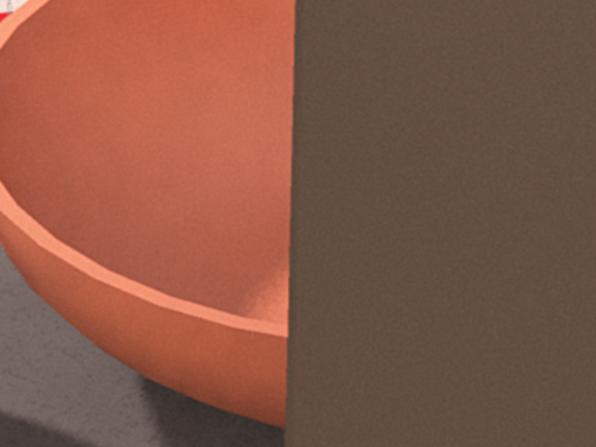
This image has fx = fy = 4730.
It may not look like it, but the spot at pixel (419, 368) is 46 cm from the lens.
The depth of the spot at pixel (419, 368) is 46 cm.
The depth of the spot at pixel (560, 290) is 44.3 cm.
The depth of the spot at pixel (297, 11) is 45.6 cm.
